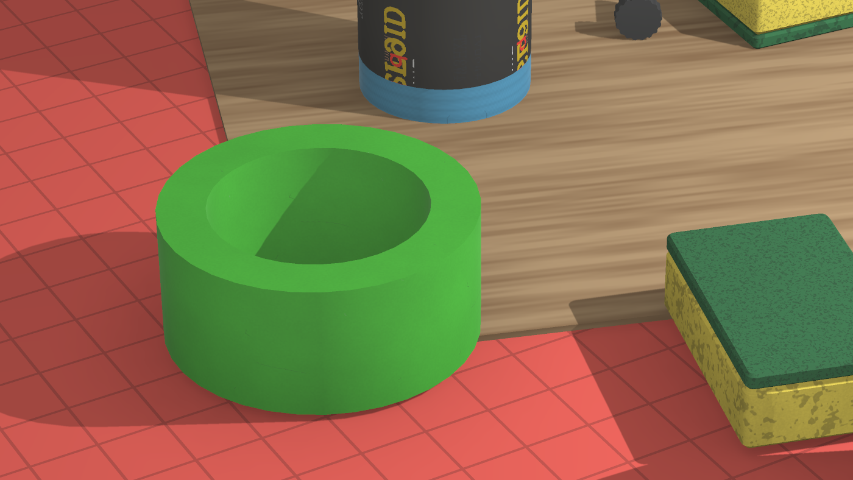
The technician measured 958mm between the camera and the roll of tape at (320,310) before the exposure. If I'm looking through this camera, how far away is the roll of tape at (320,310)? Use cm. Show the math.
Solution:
Depth = 95.8 cm (as stated)
There's nothing to calculate: the depth is 95.8 cm.
